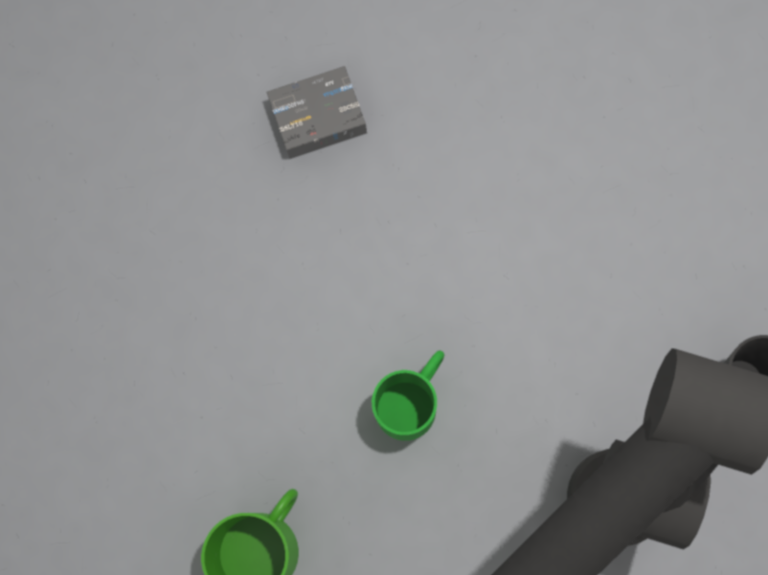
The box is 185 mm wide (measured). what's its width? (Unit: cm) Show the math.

Actual span ≈ 18.5 cm (your figure)
There's nothing to calculate: the width is 18.5 cm.
